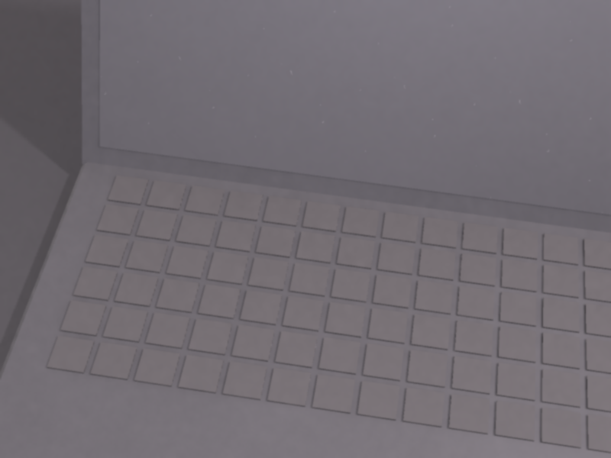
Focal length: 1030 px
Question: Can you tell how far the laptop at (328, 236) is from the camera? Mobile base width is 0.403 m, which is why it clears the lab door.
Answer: 0.486 m

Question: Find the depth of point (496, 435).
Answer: 0.424 m

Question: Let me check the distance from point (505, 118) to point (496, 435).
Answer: 0.146 m

